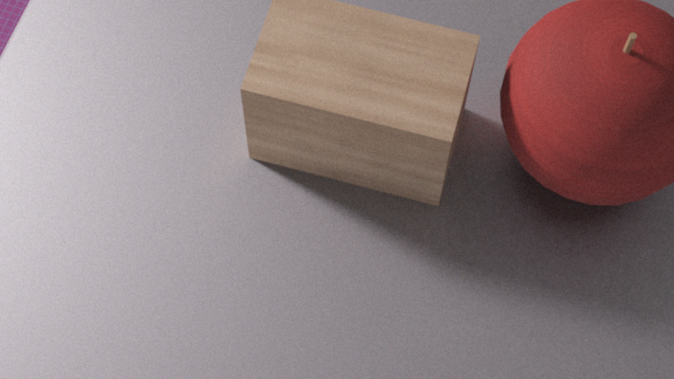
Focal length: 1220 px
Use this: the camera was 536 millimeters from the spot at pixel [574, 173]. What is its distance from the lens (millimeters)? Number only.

536

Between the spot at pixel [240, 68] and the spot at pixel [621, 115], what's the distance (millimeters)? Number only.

201

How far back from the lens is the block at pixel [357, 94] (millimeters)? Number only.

537

